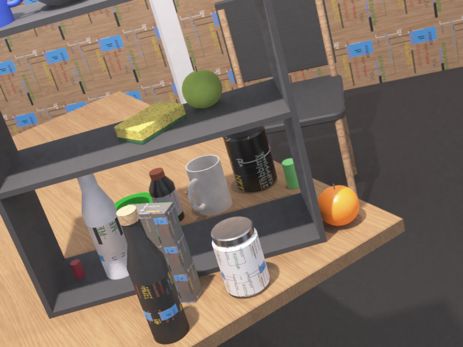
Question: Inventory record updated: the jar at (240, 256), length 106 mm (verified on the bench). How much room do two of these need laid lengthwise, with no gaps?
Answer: 212 mm.

